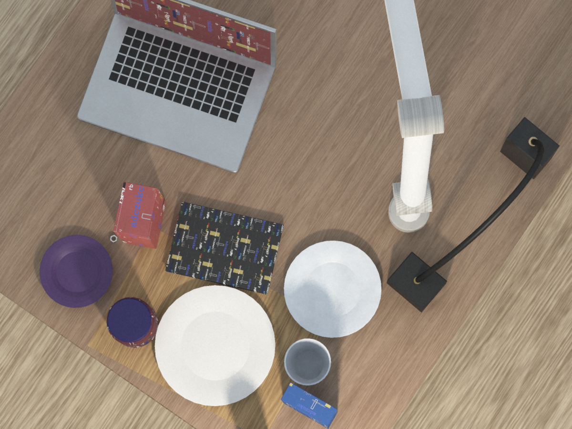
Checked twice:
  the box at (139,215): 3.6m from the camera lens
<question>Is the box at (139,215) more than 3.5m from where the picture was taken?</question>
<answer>Yes</answer>
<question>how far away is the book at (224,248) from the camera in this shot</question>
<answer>The depth is 3.8m.</answer>
